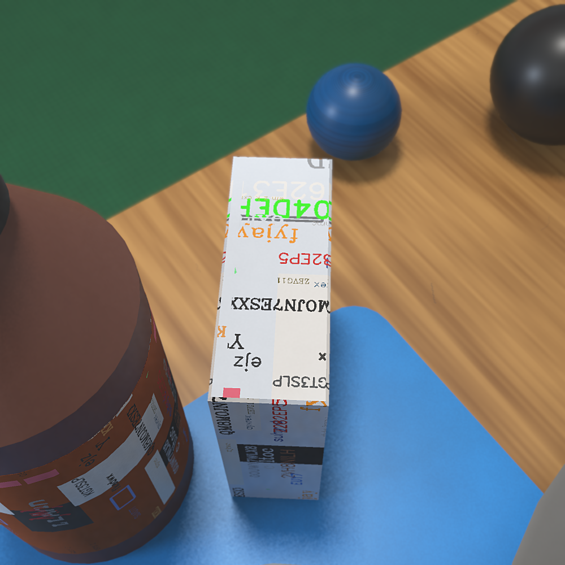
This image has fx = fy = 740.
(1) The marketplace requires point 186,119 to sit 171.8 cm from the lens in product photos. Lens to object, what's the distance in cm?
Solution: 147.9 cm.
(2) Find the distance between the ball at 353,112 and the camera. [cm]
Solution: 29.1 cm.
